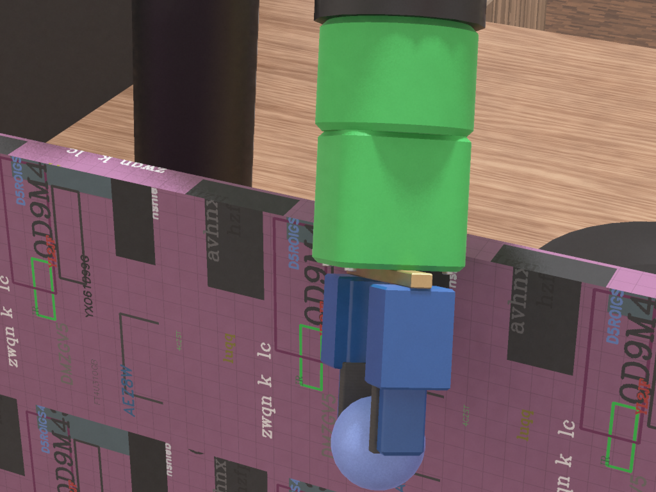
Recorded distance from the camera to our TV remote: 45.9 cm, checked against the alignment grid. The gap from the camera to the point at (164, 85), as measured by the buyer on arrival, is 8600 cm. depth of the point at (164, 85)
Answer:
That 8600 cm doesn't fit this picture. I'd estimate 87.1 cm.
